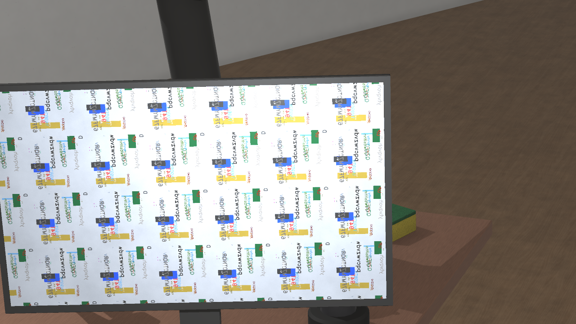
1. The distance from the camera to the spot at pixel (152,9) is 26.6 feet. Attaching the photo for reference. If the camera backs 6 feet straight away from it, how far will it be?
32.6 feet
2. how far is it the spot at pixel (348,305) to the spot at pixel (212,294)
0.8 feet
